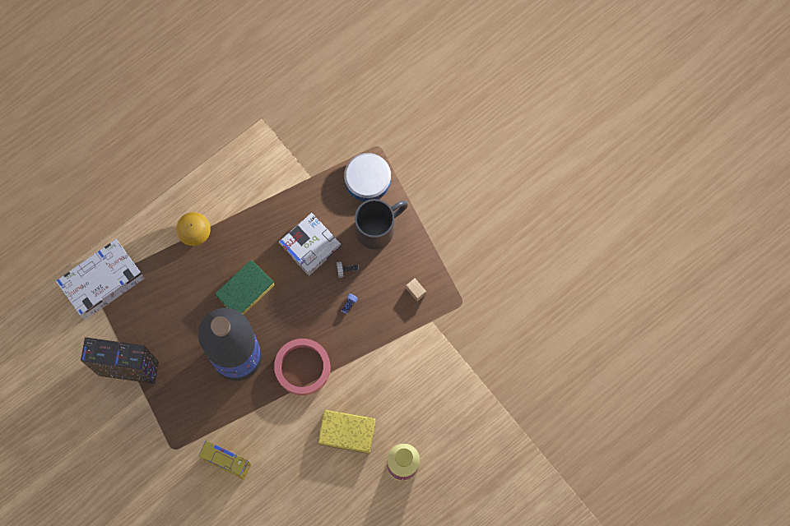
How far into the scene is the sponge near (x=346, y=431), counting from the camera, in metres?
2.7 m.
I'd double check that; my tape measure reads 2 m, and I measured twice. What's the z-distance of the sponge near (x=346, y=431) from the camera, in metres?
2 m.
